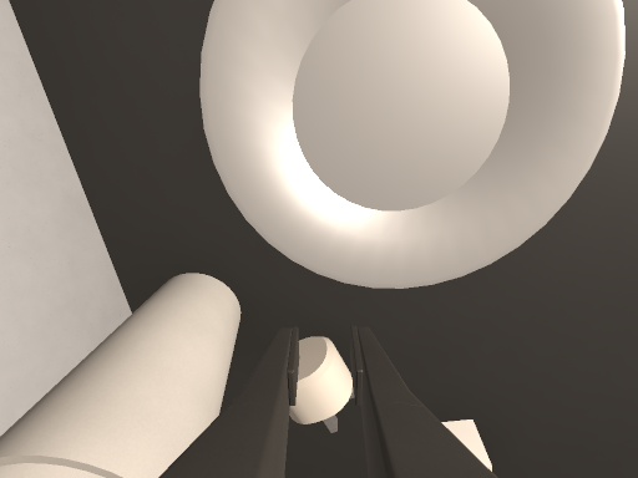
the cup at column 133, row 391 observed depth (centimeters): 11.6
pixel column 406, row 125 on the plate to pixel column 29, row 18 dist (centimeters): 16.4
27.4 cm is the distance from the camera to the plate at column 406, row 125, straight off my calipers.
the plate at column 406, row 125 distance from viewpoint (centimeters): 27.4
